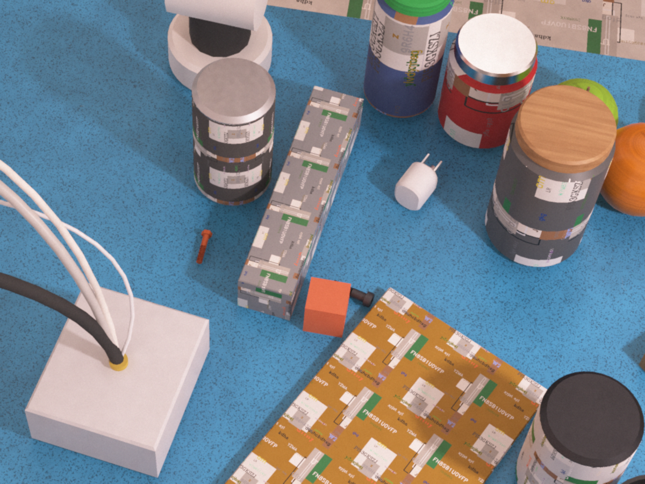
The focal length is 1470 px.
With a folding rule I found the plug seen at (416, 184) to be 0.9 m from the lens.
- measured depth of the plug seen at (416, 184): 0.9 m
